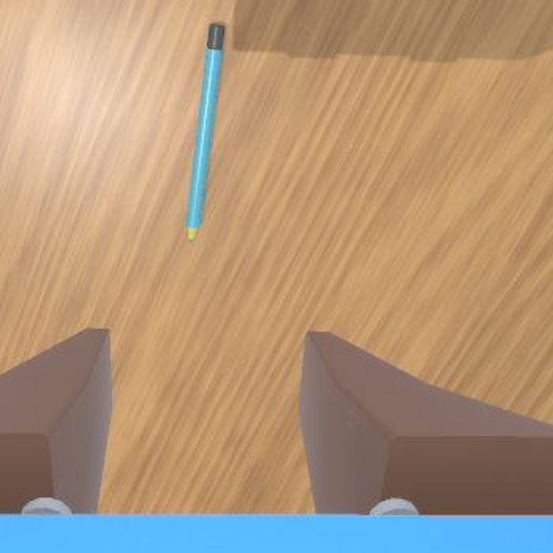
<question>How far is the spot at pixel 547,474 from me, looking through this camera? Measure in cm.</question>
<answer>Around 7 centimeters.</answer>
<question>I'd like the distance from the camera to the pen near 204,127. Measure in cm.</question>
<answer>Around 36.1 centimeters.</answer>
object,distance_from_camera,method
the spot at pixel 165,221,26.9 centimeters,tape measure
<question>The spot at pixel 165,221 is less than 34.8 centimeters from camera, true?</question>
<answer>Yep.</answer>
